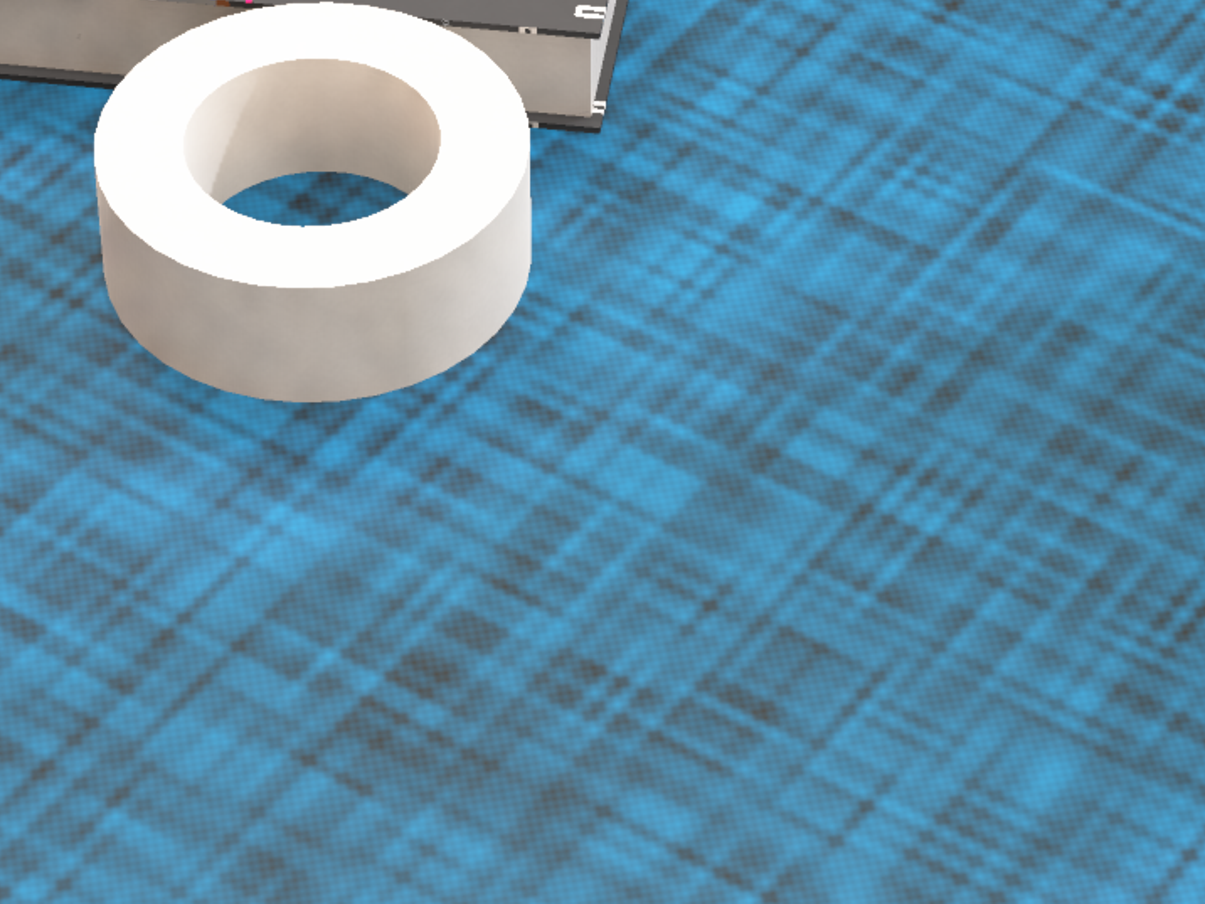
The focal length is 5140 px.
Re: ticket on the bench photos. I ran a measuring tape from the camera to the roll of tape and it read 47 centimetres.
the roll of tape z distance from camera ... 47 centimetres
